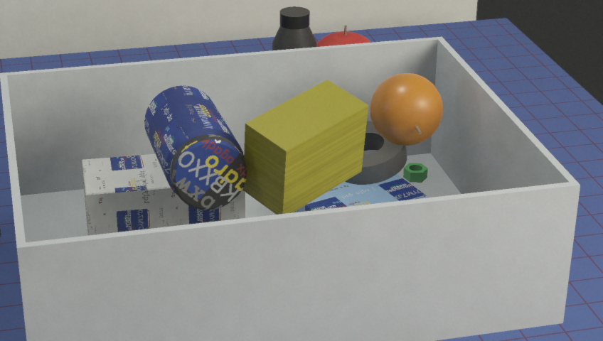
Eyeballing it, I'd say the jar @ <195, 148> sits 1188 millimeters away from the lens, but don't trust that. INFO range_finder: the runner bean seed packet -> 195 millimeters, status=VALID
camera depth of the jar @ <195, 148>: 935 millimeters
